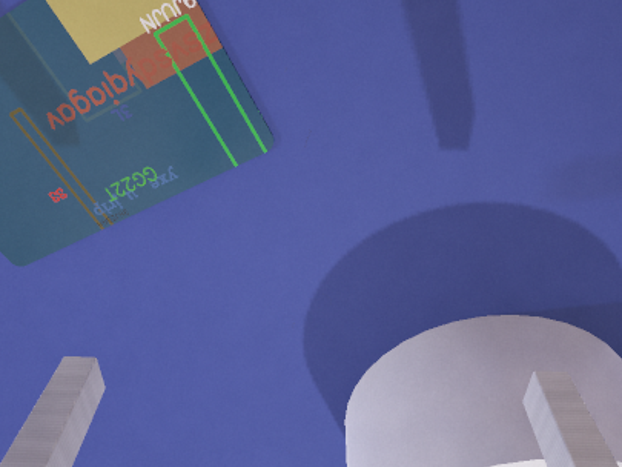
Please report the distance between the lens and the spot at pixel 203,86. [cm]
12.4 centimeters

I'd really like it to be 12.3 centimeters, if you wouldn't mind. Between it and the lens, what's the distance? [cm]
12.4 centimeters

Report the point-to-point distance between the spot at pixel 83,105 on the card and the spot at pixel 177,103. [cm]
2.3 centimeters

